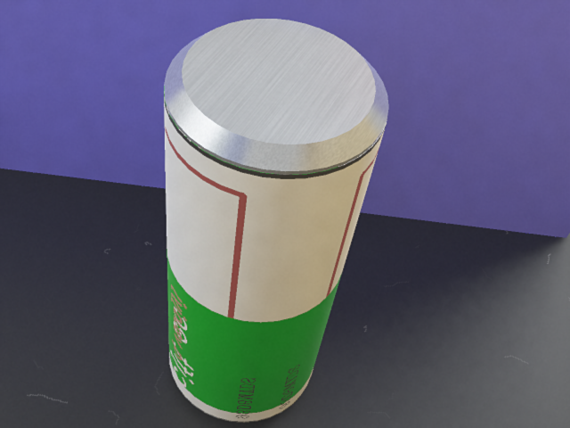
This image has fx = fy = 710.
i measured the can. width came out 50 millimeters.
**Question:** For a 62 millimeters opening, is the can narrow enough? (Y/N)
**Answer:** Y.

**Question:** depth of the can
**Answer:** Approx. 160 millimeters.

